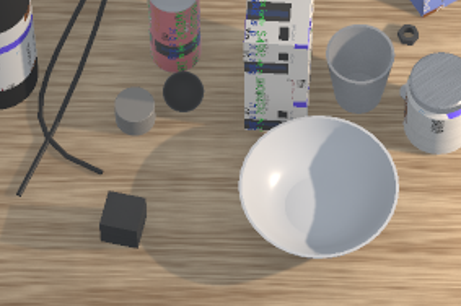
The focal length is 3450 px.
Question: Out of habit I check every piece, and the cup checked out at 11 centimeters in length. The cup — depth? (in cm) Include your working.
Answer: Physical span = 11.0 cm, as given
Opposite edges: (360, 25), (360, 113)
Span in the image = 113 - 25 = 88 px
Depth = focal length * physical span / span in the image = 3450 * 11.0 / 88 = 431.2 cm
